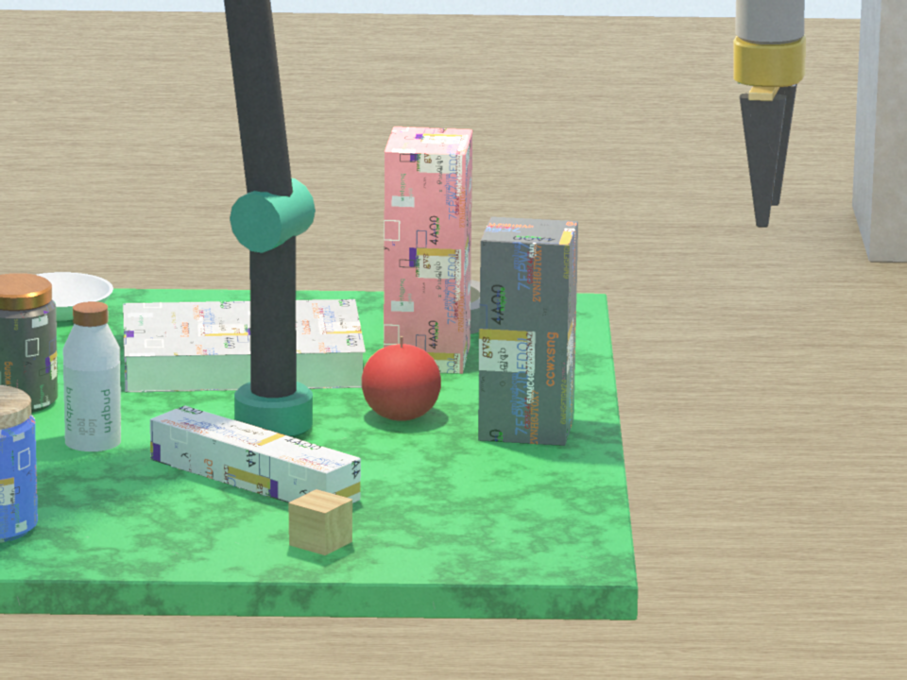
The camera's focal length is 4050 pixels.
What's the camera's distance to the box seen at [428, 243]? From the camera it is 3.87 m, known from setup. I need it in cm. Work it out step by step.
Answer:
Distance from the camera ≈ 387.0 cm (your figure)
So the depth is 387.0 cm.
